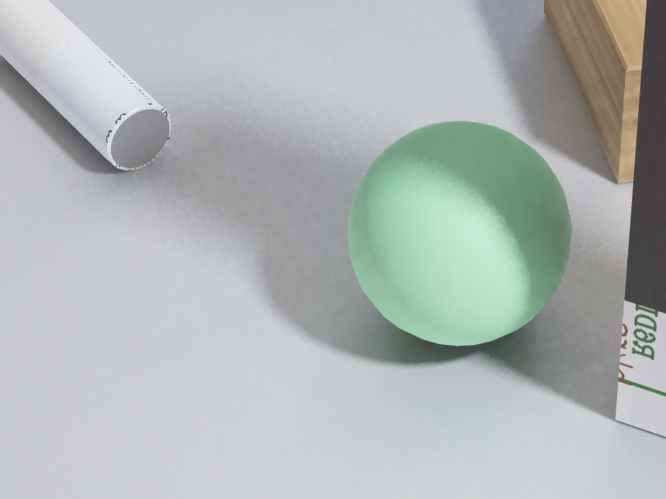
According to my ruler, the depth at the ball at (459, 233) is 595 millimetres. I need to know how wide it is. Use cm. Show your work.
Depth = 59.5 cm (from the question)
Opposite edges: (367, 171), (552, 295)
Apparent span = √((552 - 367)² + (295 - 171)²) = 223 px
Focal length ≈ 2390 px
True span = depth × apparent span / focal length = 59.5 × 223 / 2390 = 5.6 cm
